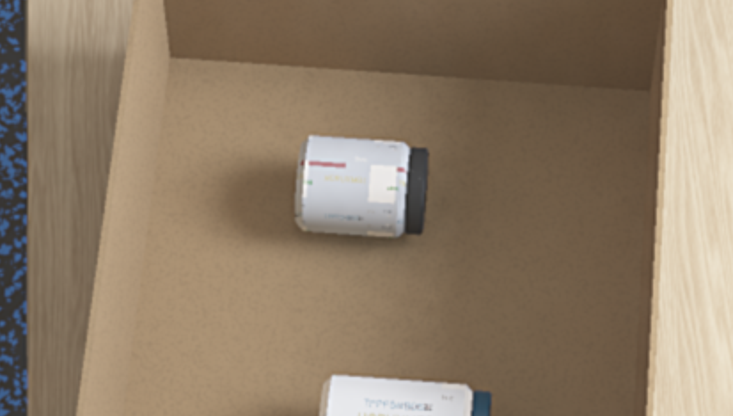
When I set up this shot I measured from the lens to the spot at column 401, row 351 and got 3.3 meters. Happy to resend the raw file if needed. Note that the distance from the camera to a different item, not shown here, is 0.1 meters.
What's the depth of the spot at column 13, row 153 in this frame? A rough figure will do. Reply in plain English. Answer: Relative to the camera, the spot at column 13, row 153 sits at a depth of 4.6 meters.
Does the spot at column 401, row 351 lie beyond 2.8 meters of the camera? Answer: Yes
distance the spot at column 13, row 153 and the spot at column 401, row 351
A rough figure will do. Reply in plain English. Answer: The distance from the spot at column 13, row 153 to the spot at column 401, row 351 is 1.4 meters.
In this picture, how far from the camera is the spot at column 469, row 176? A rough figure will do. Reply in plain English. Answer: The depth of the spot at column 469, row 176 is 3.4 meters.
